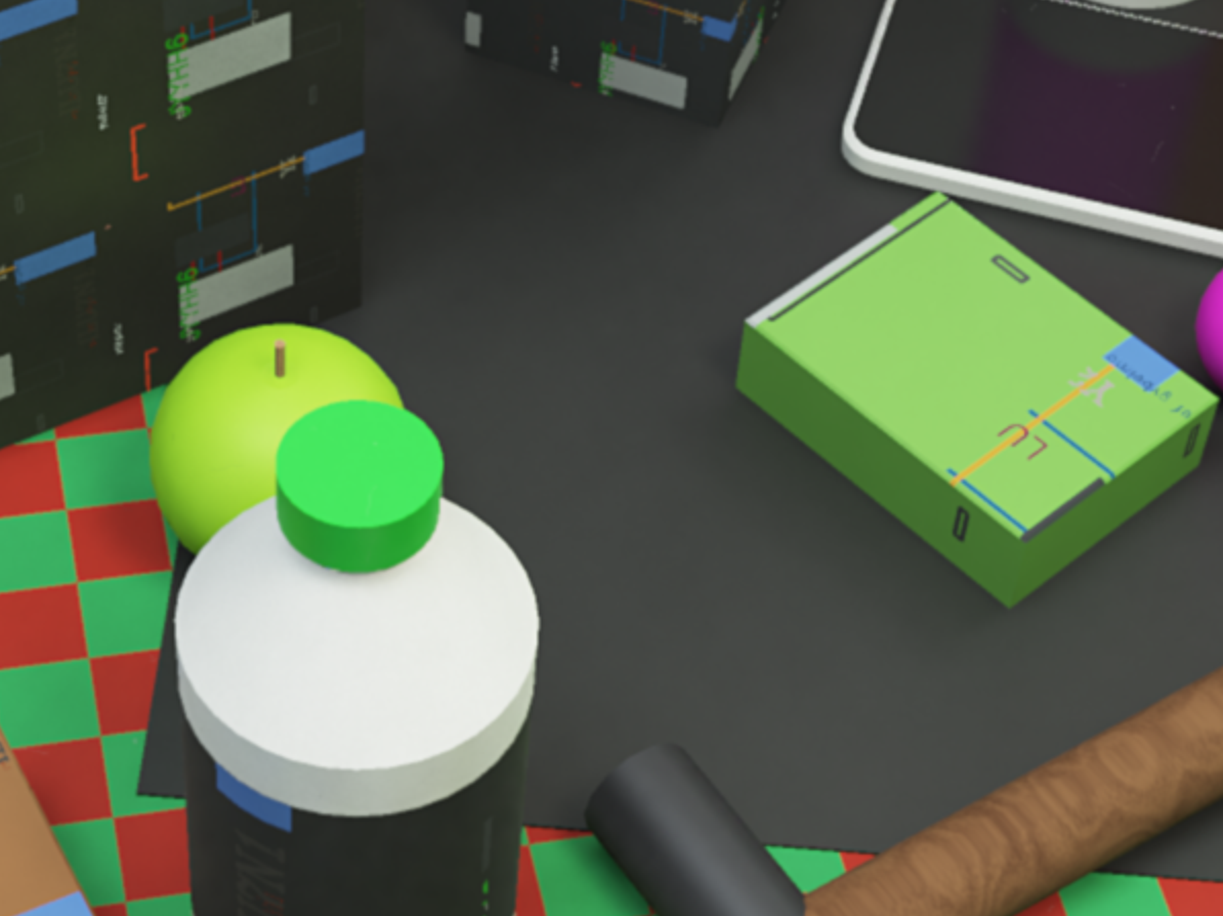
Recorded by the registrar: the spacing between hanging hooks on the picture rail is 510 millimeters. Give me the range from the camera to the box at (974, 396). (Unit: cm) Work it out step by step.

Real span ≈ 9.4 cm
Opposite edges: (823, 268), (1128, 515)
Apparent span = √((1128 - 823)² + (515 - 268)²) = 392 px
Focal length ≈ 3360 px
Distance = focal length × real span / apparent span = 3360 × 9.4 / 392 = 80.6 cm
